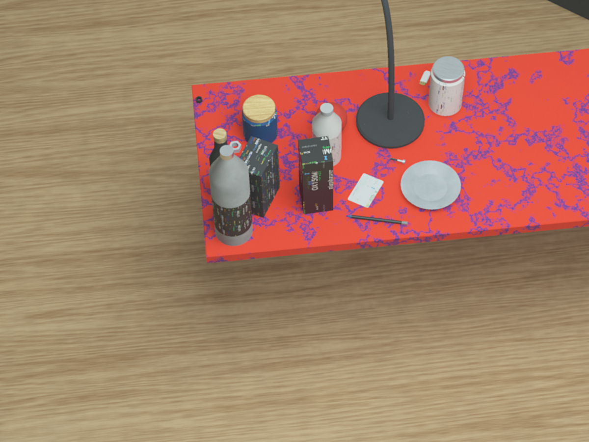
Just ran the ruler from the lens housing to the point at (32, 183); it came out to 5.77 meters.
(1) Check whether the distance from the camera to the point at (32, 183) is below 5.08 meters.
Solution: No
